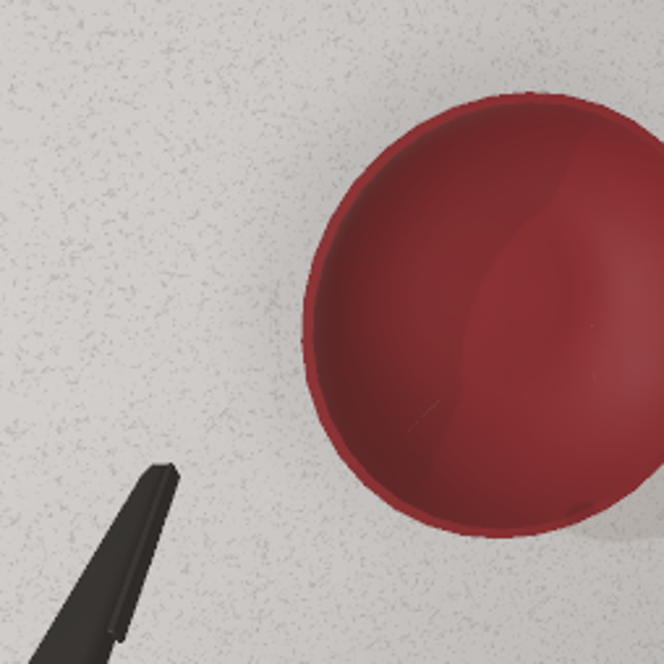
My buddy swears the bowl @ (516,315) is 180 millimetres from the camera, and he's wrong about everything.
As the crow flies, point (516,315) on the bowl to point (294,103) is 100 millimetres.
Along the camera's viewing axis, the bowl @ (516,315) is 244 millimetres out.
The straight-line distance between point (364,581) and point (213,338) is 97 millimetres.
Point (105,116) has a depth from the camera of 221 millimetres.
